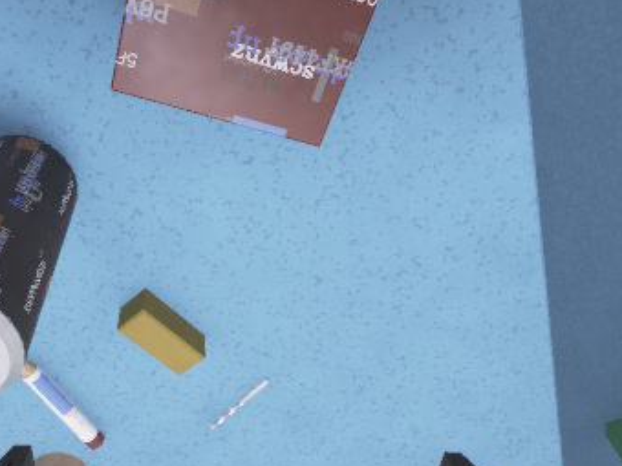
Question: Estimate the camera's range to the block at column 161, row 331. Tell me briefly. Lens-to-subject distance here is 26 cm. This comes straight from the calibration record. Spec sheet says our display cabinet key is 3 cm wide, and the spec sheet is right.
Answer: I'll go with the given 26 cm.

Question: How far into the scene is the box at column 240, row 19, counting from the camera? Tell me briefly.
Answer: The depth is 17 cm.

